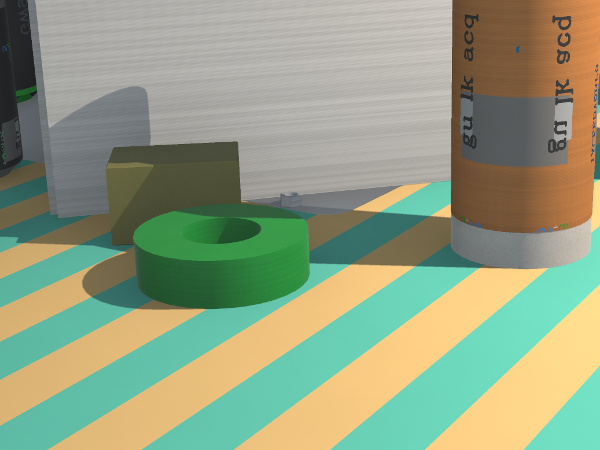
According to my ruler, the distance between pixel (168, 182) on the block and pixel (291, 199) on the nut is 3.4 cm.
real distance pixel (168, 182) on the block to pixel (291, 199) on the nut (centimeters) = 3.4
